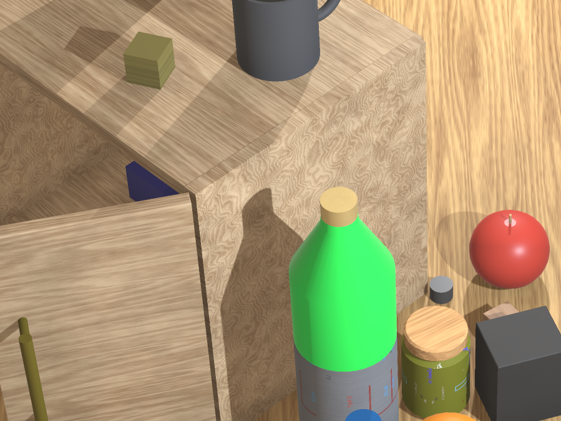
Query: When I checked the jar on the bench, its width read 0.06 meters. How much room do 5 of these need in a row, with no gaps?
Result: 0.3 meters.
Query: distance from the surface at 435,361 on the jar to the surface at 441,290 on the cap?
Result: 0.16 meters.
